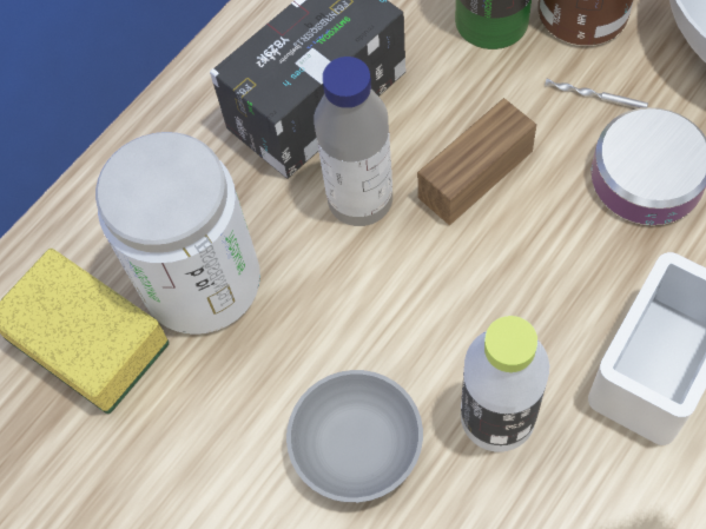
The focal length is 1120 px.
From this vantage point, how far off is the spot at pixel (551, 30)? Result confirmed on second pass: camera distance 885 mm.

885 mm.

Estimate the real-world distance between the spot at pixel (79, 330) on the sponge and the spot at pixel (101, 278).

69 mm.

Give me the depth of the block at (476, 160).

801 mm.

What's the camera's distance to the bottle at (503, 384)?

651 mm.

